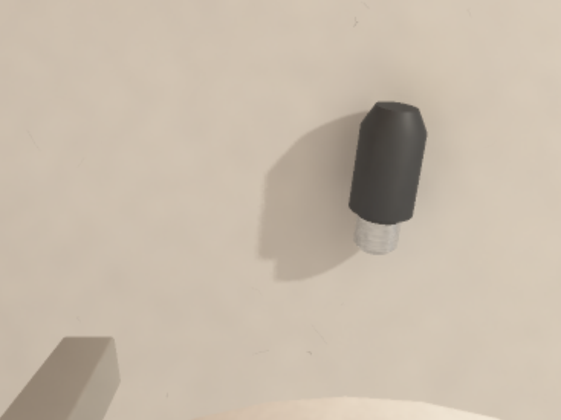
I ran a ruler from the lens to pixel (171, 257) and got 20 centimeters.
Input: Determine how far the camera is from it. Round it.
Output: 20 centimeters
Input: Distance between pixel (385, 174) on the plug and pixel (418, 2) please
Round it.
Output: around 4 centimeters
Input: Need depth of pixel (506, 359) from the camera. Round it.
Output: around 19 centimeters
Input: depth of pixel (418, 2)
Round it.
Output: around 16 centimeters
